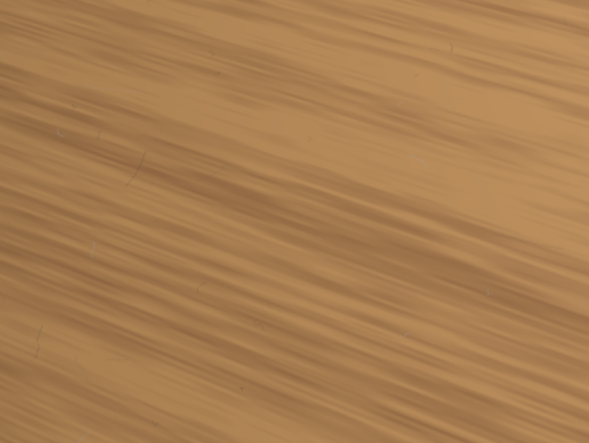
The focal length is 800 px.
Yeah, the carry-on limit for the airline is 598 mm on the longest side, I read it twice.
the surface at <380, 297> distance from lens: 242 mm
